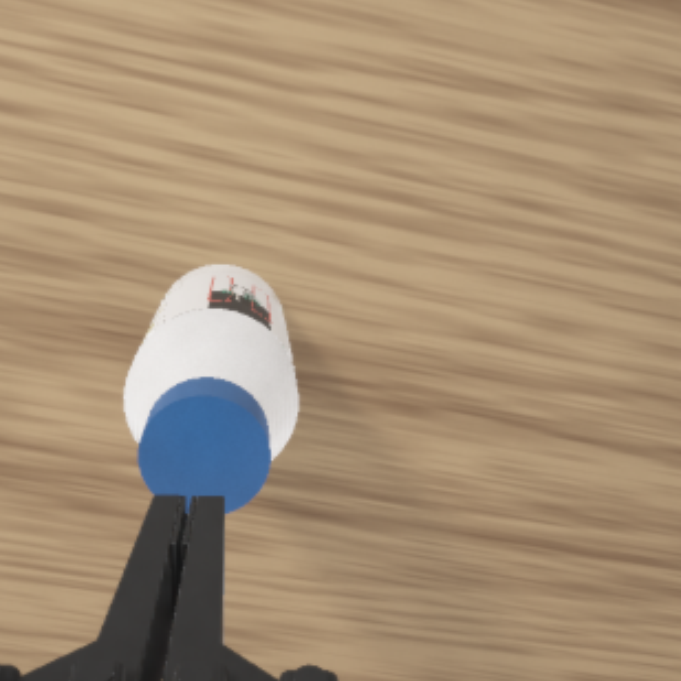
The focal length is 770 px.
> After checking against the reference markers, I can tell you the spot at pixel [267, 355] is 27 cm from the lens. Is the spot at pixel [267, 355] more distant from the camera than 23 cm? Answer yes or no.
Yes
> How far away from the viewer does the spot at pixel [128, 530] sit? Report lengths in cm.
41
